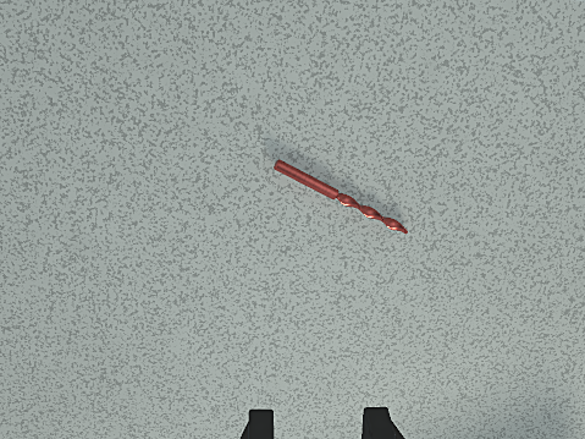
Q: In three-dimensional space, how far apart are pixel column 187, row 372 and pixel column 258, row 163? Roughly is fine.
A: Approx. 9 cm.
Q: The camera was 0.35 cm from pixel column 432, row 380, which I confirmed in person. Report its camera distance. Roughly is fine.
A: That 0.35 cm doesn't fit this picture. I'd estimate 22 cm.
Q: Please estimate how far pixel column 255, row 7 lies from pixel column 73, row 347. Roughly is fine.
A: Approx. 14 cm.
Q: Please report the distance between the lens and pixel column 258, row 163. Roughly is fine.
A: Approx. 17 cm.
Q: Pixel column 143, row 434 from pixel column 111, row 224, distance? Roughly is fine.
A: Approx. 10 cm.
